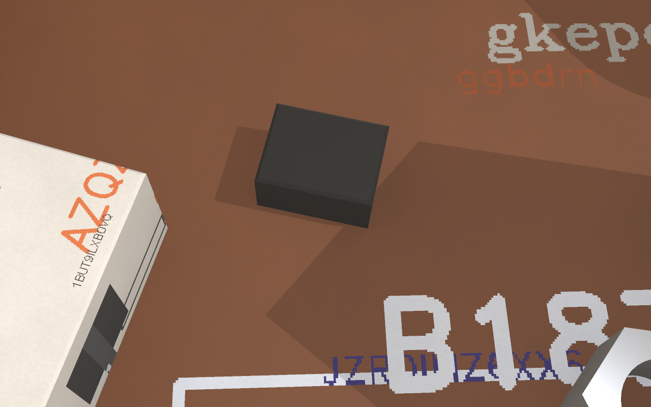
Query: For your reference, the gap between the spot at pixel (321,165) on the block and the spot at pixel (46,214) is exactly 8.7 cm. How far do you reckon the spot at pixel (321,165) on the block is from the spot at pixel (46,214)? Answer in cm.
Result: 8.7 cm
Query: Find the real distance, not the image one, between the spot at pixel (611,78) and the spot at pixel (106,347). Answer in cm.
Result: 20.9 cm
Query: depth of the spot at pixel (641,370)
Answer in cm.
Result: 24.8 cm
